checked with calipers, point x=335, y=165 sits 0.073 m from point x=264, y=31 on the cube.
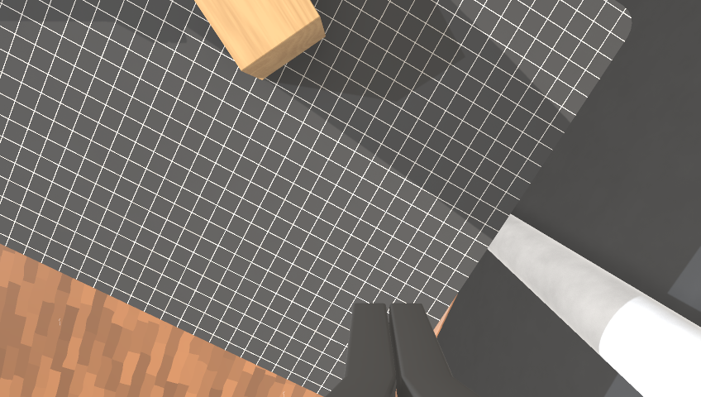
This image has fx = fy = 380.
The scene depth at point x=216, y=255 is 0.206 m.
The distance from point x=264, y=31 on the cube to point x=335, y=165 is 0.073 m.
